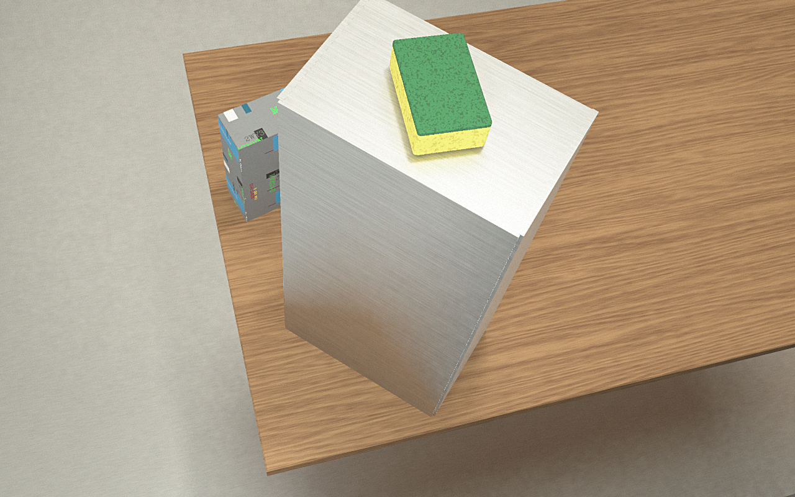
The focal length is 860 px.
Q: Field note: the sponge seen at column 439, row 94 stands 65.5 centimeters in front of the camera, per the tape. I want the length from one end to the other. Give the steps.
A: Distance from the camera = 65.5 cm (as stated)
Edges: (425, 36), (455, 149)
Span in pixels = √((455 − 425)² + (149 − 36)²) = 117 px
Physical span = distance from the camera × span in pixels / focal length = 65.5 × 117 / 860 = 8.9 cm
